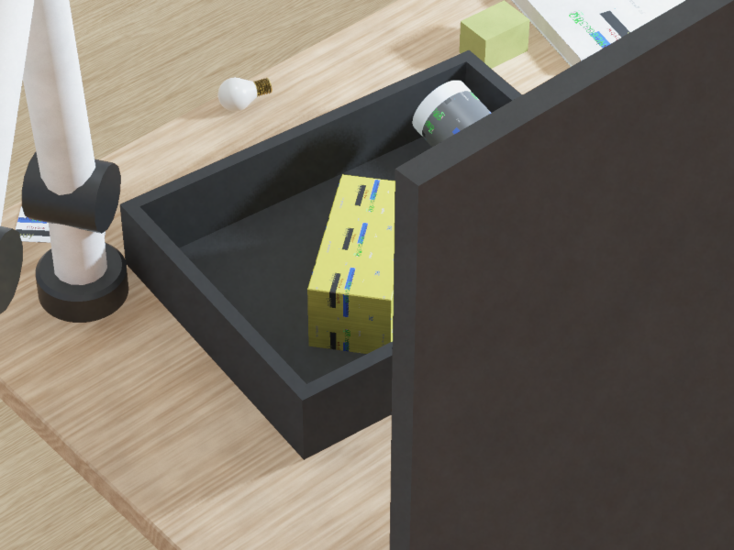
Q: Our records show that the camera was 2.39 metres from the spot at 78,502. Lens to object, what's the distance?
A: 2.39 metres
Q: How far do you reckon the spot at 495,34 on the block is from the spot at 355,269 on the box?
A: approx. 0.37 metres
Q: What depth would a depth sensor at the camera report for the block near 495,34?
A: approx. 2.04 metres
